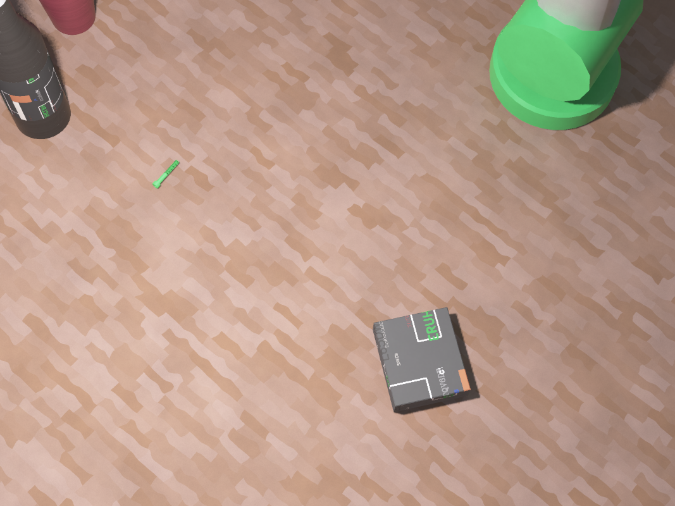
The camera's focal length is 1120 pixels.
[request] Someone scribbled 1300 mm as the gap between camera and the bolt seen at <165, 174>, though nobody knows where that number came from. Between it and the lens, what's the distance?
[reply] Roughly 1190 mm.
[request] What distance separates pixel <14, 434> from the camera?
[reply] It's roughly 1086 mm from the lens.
